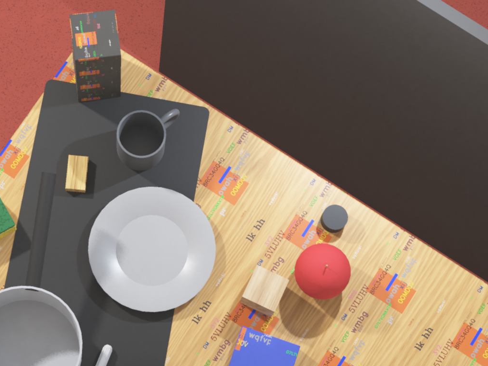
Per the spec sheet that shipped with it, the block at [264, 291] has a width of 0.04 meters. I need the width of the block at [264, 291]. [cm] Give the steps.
Real size ≈ 4.0 cm, as given
No estimate is needed, so the answer is 4.0 cm.
